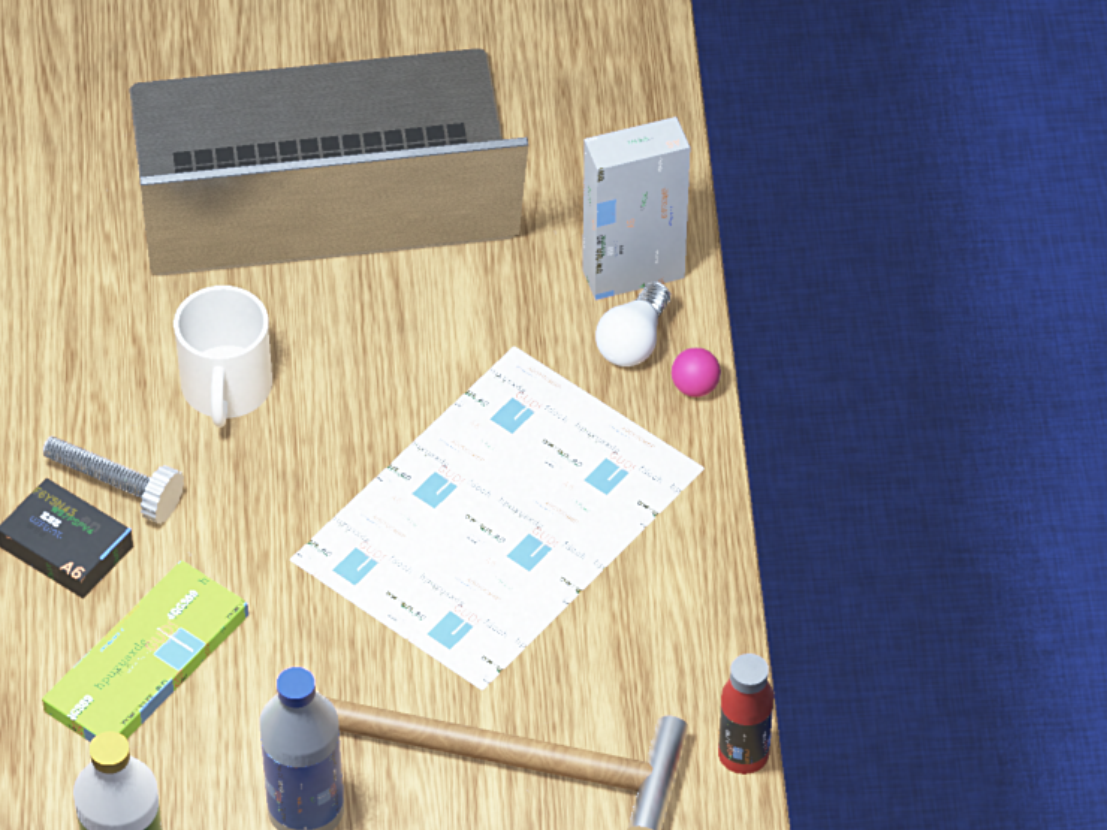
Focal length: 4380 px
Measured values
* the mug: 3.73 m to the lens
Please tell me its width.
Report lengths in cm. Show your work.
Distance from the camera = 373.0 cm (given)
Opposite edges: (178, 360), (270, 351)
Apparent size = √((270 − 178)² + (360 − 351)²) = 92 px
True size = distance from the camera × apparent size / focal length = 373.0 × 92 / 4380 = 7.8 cm
